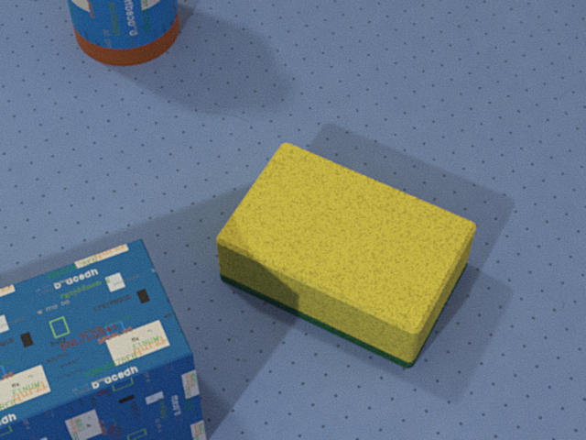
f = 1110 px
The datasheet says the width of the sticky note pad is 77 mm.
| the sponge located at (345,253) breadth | 80 mm |
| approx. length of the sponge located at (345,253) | 115 mm |
